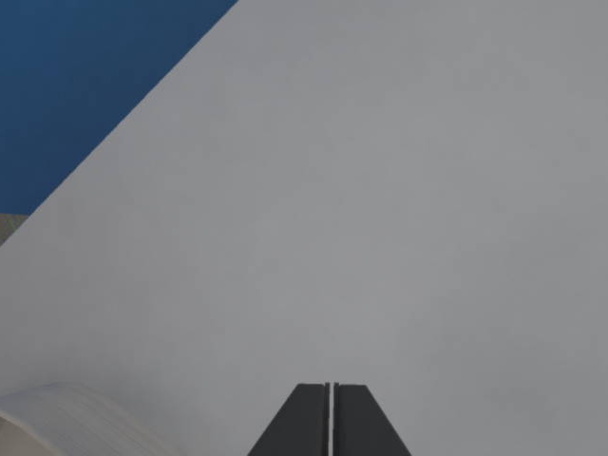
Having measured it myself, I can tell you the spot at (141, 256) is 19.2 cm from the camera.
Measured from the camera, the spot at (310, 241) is 16.6 cm away.
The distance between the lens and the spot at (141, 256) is 19.2 cm.
